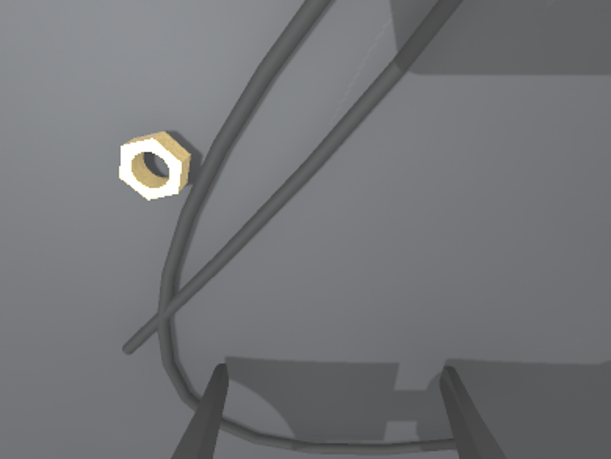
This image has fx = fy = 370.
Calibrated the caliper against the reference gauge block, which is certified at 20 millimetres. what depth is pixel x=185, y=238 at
97 millimetres

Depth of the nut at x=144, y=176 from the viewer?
89 millimetres

